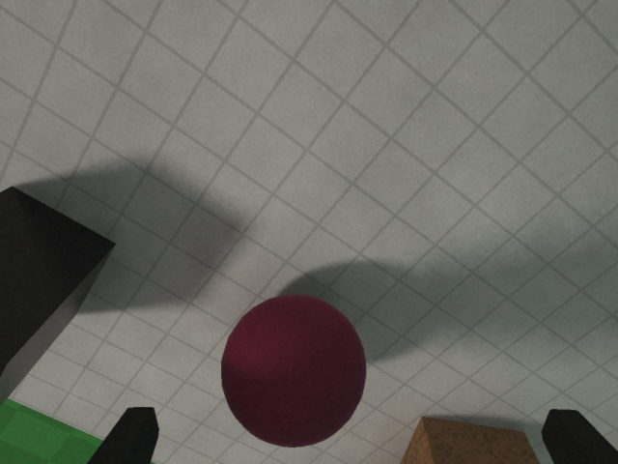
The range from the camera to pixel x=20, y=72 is 4.2 inches.
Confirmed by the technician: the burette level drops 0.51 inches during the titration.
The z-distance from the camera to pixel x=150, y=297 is 5.5 inches.
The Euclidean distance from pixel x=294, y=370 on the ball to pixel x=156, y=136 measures 2.9 inches.
